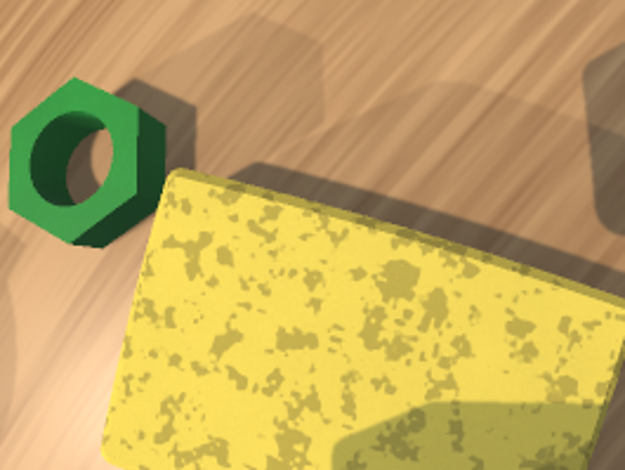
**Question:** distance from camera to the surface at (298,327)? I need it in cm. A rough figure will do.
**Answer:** 12 cm.

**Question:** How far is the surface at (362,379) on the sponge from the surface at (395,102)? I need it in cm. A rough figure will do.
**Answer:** 6 cm.

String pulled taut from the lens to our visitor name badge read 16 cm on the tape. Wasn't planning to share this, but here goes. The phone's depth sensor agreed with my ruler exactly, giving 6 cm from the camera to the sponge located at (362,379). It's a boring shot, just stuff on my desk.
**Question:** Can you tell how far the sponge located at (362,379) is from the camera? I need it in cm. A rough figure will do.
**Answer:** 6 cm.

